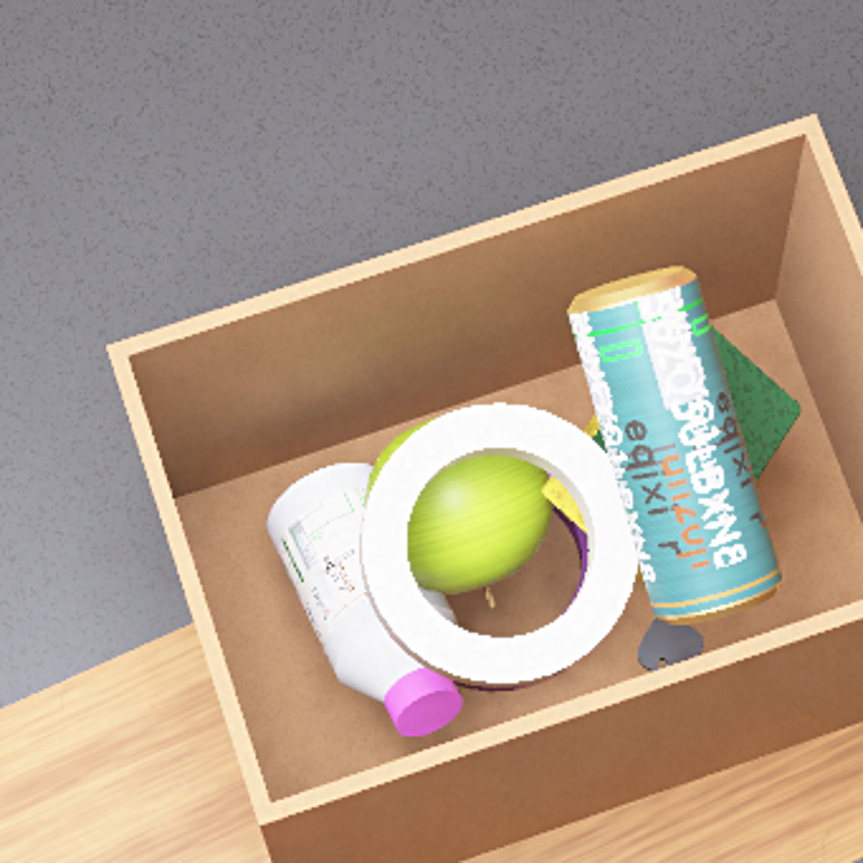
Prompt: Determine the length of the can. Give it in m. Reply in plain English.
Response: Roughly 0.14m at its longest.

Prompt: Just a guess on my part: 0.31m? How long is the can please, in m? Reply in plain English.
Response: Approximately 0.14m.

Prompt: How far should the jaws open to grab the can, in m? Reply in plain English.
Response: Around 0.05m, I'd say.

